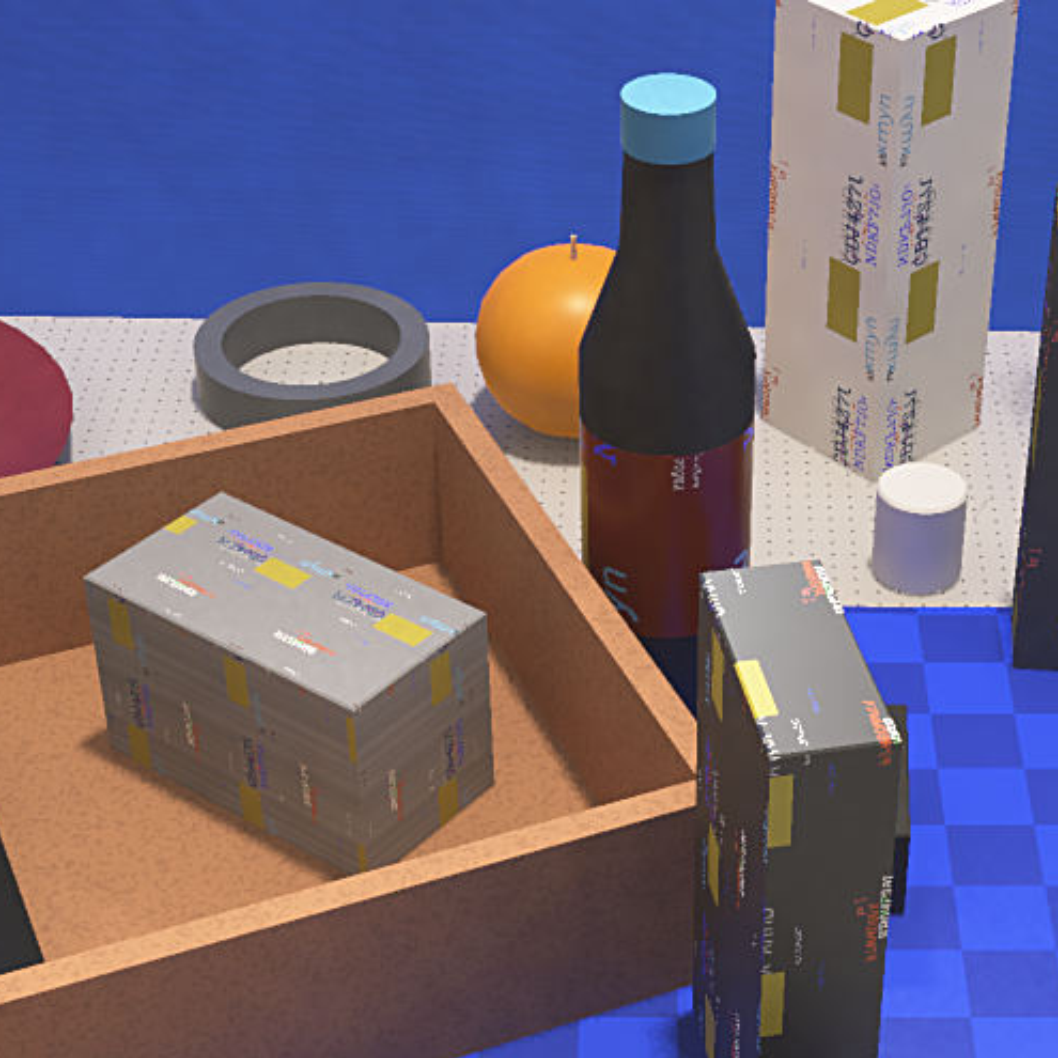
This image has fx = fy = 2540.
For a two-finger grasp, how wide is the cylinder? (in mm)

about 33 mm

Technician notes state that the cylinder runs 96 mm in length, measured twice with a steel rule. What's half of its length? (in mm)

48 mm

